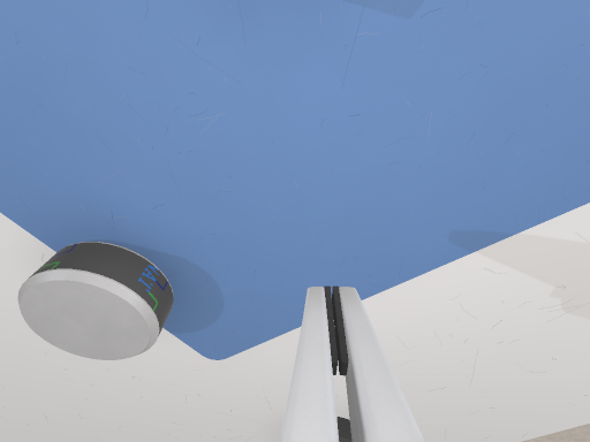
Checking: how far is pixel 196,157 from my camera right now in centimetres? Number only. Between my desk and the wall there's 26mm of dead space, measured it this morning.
16.1

